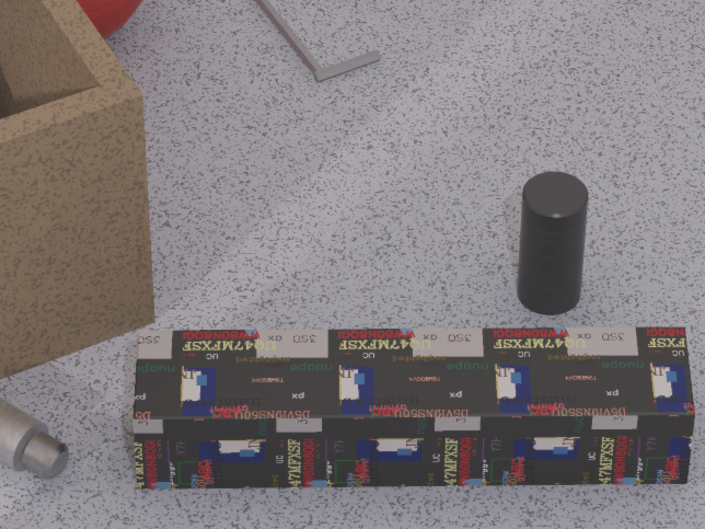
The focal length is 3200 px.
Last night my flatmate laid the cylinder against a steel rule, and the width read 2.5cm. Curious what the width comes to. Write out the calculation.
Actual size ≈ 2.5 cm (from the question)
No estimate is needed, so the answer is 2.5 cm.
